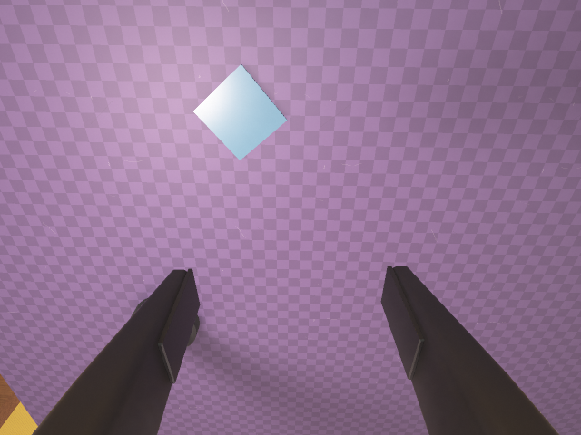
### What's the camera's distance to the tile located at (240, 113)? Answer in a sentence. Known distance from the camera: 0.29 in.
About 11.9 in, going by the photo. Is 0.29 in a typo?

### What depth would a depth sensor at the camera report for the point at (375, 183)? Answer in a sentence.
The depth is 13.3 in.

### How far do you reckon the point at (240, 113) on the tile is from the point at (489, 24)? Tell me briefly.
Roughly 8.9 in.

